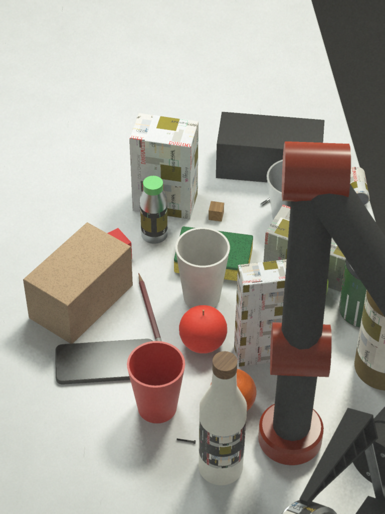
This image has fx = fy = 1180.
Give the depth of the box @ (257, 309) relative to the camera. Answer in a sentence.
Seen from the camera, the box @ (257, 309) lies at a depth of 162 cm.

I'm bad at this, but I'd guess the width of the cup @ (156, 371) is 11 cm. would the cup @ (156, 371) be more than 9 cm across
no

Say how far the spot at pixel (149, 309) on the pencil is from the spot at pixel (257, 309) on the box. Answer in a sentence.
Between the spot at pixel (149, 309) on the pencil and the spot at pixel (257, 309) on the box, the distance is 22 cm.

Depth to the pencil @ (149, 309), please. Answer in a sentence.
The scene depth at the pencil @ (149, 309) is 177 cm.

